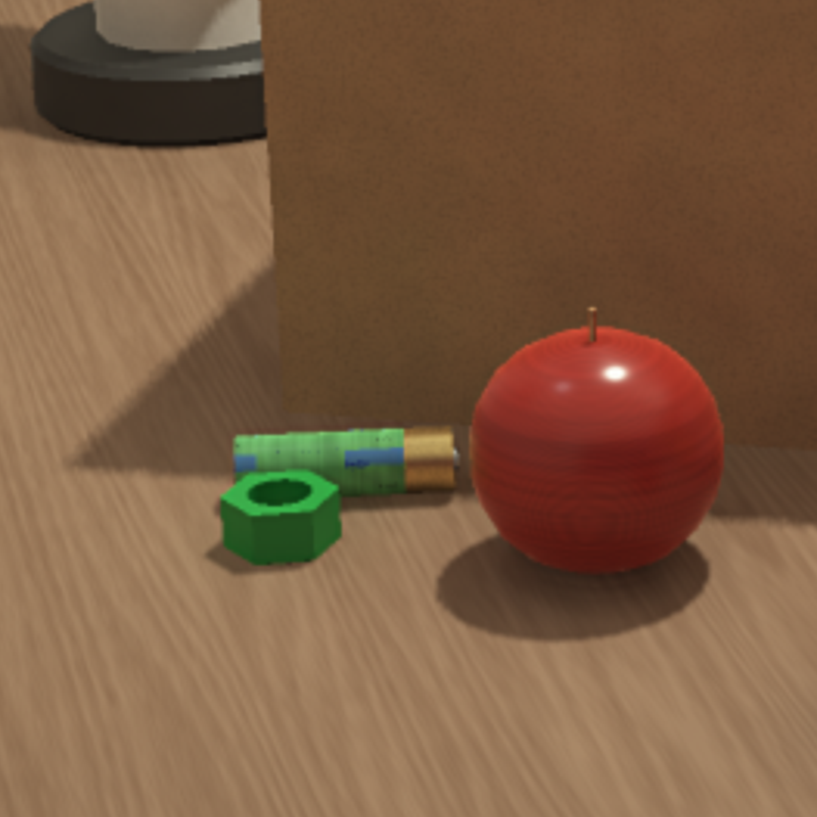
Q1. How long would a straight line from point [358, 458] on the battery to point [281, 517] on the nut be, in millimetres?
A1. 48 mm

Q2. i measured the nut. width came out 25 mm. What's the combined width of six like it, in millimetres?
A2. 150 mm

